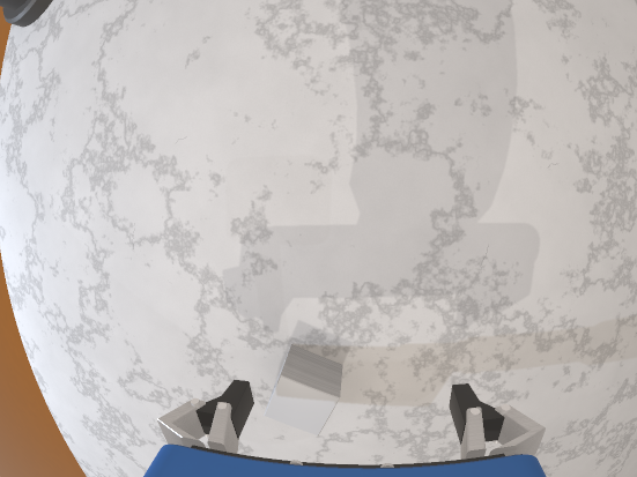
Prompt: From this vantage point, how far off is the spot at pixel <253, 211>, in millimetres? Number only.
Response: 192

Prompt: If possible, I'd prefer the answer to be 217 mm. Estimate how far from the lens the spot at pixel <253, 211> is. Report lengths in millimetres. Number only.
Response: 192

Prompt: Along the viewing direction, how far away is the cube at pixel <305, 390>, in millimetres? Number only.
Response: 173

